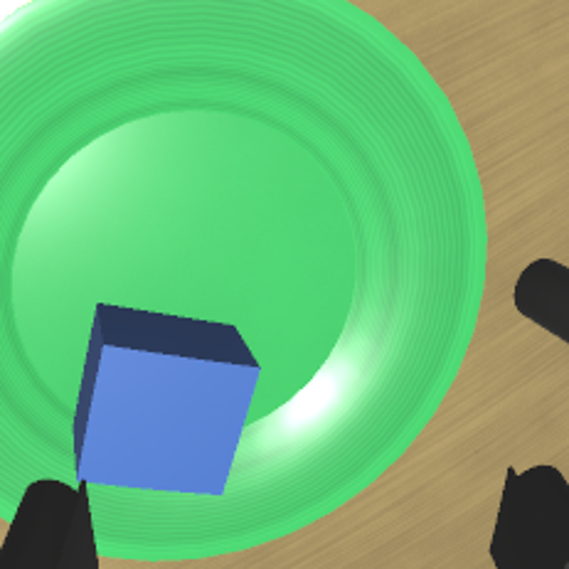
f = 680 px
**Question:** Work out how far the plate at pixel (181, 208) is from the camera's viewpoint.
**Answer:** It's roughly 17.2 centimeters from the lens.

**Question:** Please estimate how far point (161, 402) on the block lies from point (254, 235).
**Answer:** Roughly 5.2 centimeters.

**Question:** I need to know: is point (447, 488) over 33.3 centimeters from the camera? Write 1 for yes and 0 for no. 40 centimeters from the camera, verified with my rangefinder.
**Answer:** 1

